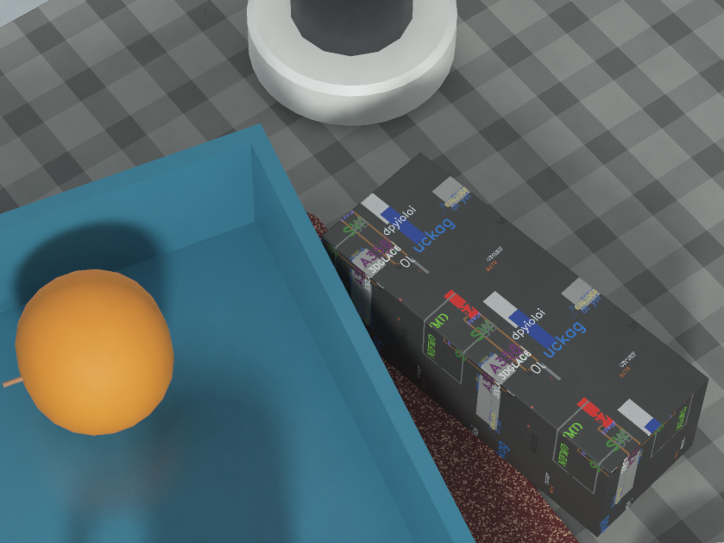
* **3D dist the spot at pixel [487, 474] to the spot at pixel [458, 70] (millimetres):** 255
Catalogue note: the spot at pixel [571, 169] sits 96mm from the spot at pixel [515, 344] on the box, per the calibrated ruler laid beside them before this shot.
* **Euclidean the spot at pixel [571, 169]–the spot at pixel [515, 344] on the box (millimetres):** 96
